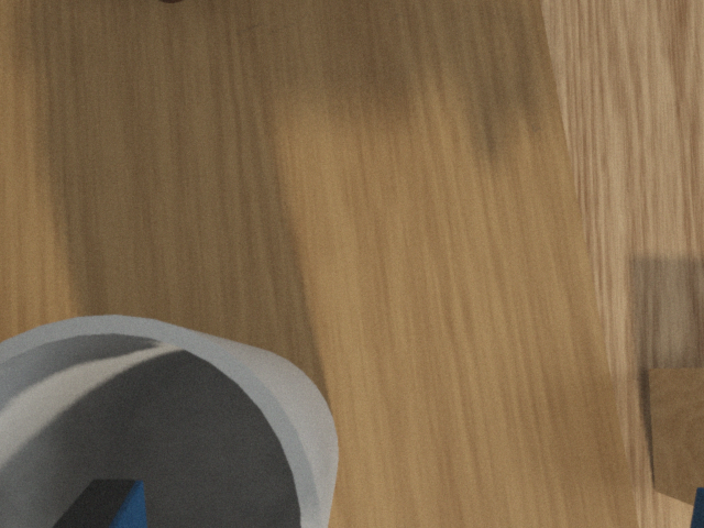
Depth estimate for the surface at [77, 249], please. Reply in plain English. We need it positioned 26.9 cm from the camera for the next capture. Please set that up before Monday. The z-distance from the camera to the surface at [77, 249] is 20.9 cm.
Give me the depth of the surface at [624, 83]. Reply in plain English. Relative to the camera, the surface at [624, 83] sits at a depth of 21.9 cm.
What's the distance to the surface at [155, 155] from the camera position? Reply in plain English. The surface at [155, 155] sits 21.4 cm from the camera.
